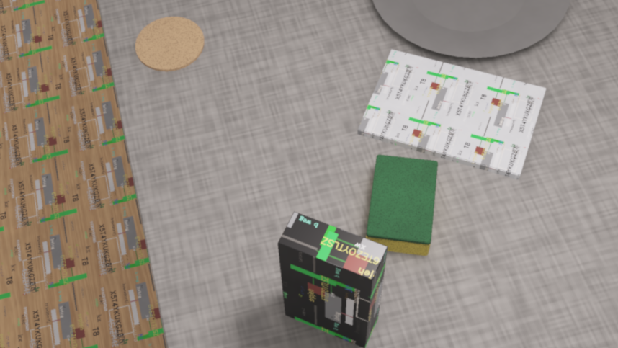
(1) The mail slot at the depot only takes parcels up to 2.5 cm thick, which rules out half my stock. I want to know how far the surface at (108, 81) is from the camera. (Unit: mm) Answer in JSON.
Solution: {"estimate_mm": 2075}
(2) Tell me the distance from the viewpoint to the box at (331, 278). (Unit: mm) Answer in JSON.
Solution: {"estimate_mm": 792}
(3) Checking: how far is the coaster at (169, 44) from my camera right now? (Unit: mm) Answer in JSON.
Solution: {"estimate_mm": 1135}
